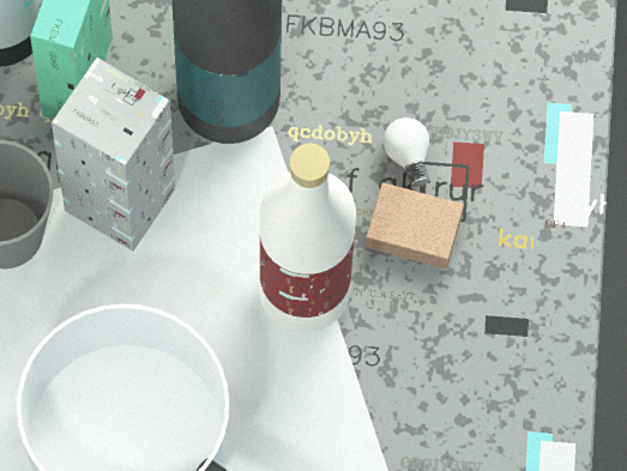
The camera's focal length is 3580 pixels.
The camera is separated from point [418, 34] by 3.08 m.
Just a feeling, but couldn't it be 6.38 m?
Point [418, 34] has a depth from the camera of 3.08 m.
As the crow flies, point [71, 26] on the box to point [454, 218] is 0.37 m.
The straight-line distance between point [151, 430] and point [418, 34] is 0.42 m.
